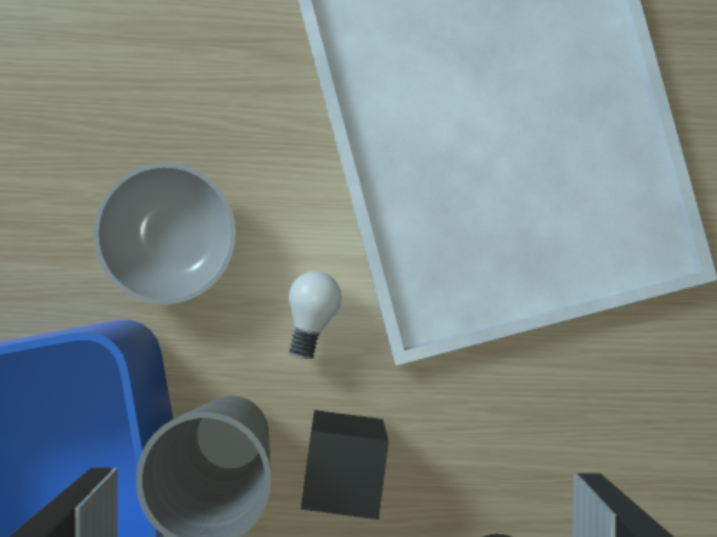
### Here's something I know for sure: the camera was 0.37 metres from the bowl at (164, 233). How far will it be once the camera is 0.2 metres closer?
0.17 metres

